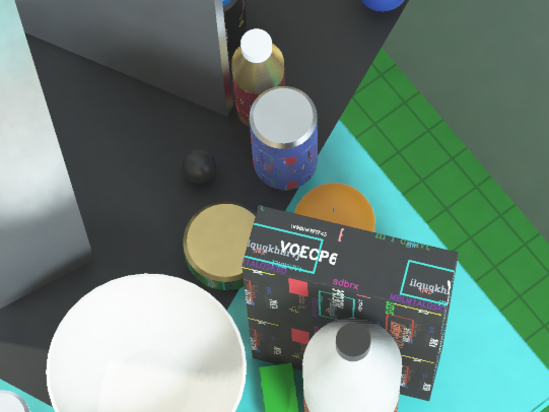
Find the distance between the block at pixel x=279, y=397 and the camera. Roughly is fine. Roughly 7 feet from the viewpoint.
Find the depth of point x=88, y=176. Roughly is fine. The camera is 8 feet from point x=88, y=176.
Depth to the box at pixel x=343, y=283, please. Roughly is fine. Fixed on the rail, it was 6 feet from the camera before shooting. According to the information above, 6 feet.
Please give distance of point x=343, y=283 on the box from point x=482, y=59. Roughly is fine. It comes to 3 feet.
